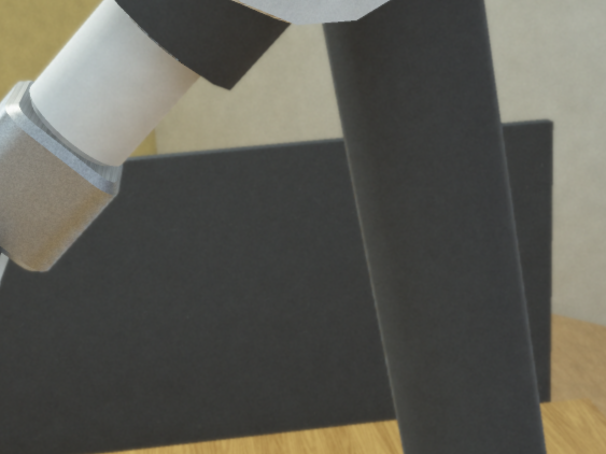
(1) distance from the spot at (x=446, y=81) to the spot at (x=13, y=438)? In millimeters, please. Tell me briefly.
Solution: Roughly 928 mm in a straight line.
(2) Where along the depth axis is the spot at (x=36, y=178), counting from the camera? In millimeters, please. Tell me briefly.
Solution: Roughly 397 mm from the viewpoint.
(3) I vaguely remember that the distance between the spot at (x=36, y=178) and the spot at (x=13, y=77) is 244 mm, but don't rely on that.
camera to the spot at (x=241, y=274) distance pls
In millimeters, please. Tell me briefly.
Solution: About 1200 mm.
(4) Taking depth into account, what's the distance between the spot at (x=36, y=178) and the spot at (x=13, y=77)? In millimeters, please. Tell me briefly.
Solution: Approximately 4260 mm.
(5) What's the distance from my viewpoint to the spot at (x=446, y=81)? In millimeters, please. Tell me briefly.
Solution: Roughly 445 mm.
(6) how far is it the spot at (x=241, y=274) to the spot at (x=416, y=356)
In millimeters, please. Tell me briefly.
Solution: 720 mm or so.
